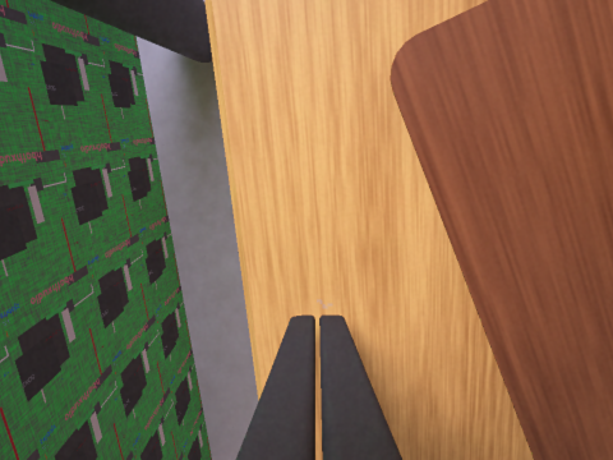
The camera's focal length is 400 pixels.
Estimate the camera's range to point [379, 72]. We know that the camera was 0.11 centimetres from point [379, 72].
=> It looks closer to 9.1 centimetres, so I'd double-check that 0.11 centimetres.
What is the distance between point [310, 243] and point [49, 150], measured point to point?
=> 50.8 centimetres
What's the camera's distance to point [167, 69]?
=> 75.1 centimetres
